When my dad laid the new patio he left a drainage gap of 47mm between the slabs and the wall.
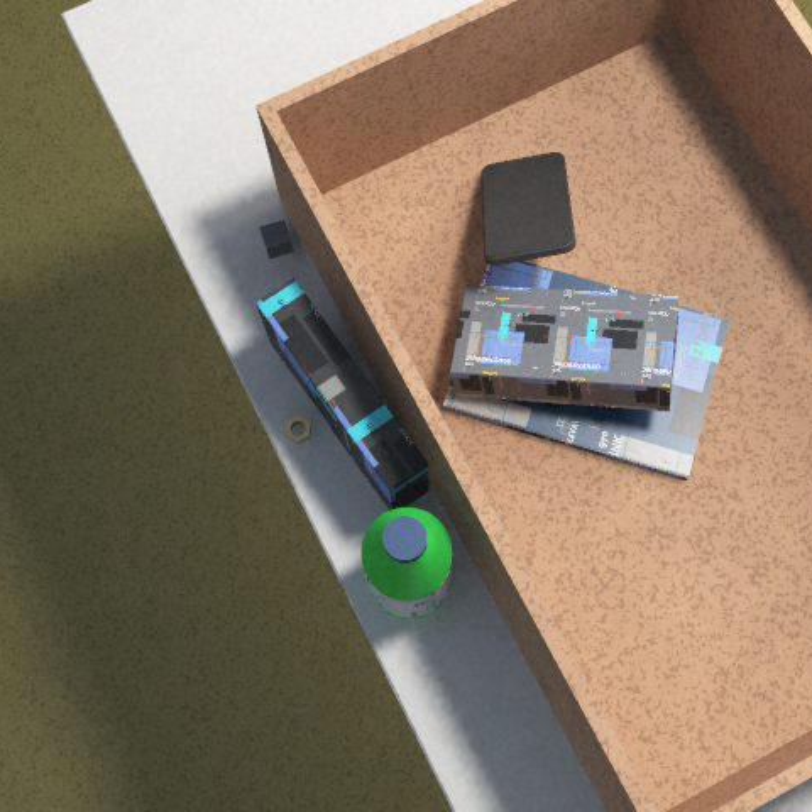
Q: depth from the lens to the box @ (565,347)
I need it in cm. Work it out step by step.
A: Actual size ≈ 9.2 cm
Edges: (560, 403), (568, 290)
Size in pixels = sqrt((568 - 560)^2 + (403 - 290)^2) = 113 px
Focal length ≈ 1360 px
Distance from the camera = focal length * actual size / size in pixels = 1360 * 9.2 / 113 = 110.7 cm
